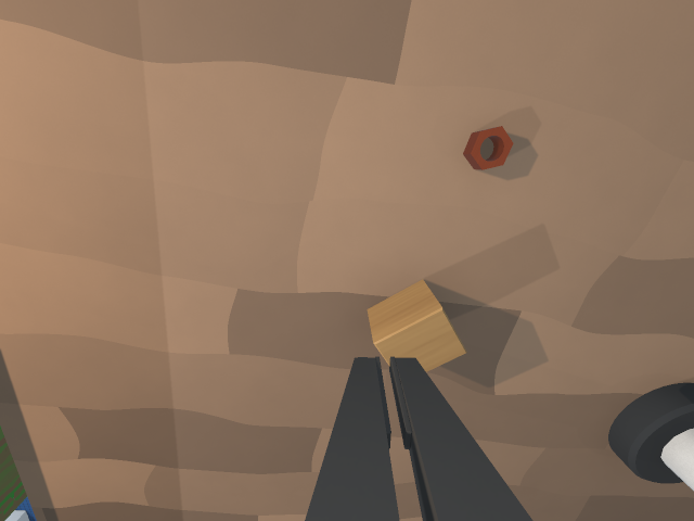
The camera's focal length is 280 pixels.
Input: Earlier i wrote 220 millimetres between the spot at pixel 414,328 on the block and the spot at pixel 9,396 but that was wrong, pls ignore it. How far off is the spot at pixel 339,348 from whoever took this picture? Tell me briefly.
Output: Somewhere near 196 millimetres.
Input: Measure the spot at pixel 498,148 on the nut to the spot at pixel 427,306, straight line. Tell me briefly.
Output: Estimated: 93 millimetres.
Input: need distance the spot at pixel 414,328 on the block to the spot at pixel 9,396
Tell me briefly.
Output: Approximately 298 millimetres.
